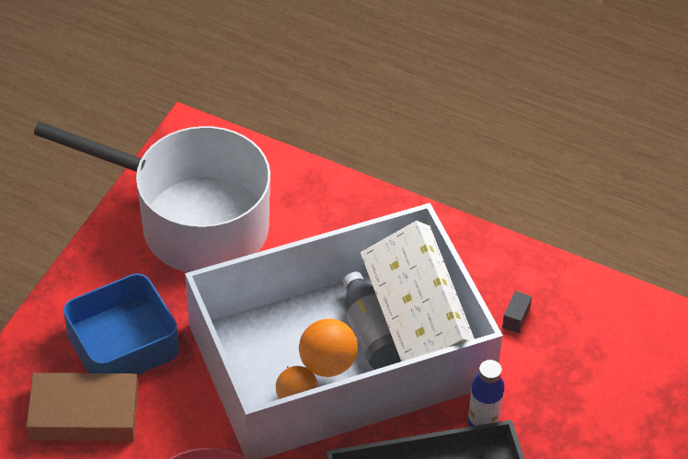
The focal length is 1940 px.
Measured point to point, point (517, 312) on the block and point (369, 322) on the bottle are 0.2 meters apart.
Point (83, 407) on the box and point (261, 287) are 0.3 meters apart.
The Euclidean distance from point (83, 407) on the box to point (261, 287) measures 0.3 meters.
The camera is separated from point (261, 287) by 2.7 meters.
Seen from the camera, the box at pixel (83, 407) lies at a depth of 2.5 meters.
